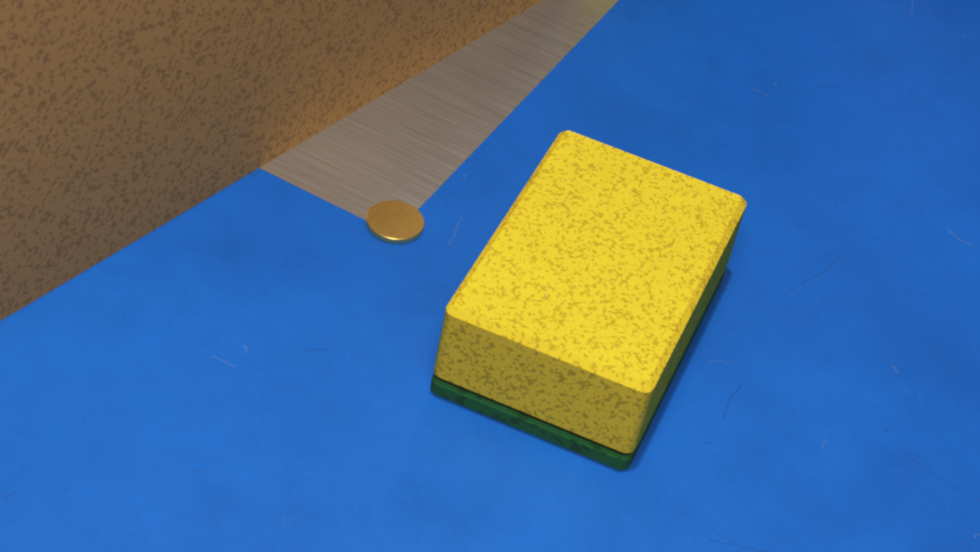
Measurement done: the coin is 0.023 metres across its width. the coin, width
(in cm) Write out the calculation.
True span = 2.3 cm (as stated)
No estimate is needed, so the answer is 2.3 cm.
